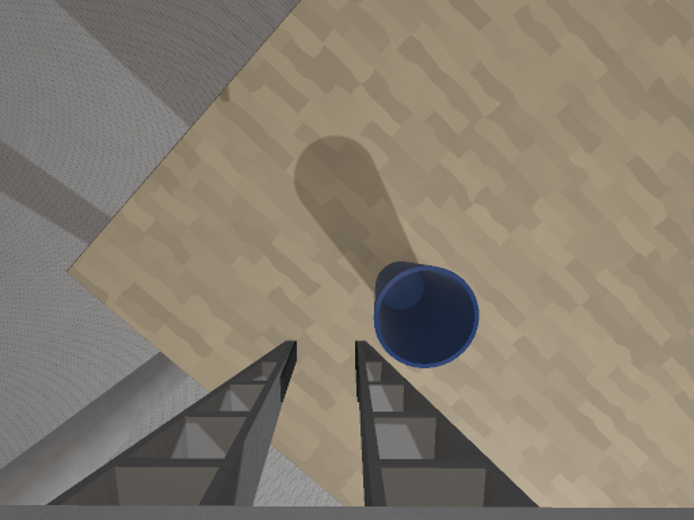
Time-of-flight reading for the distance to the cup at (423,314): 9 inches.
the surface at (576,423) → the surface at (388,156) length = 10 inches
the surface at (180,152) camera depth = 9 inches
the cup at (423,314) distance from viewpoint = 9 inches
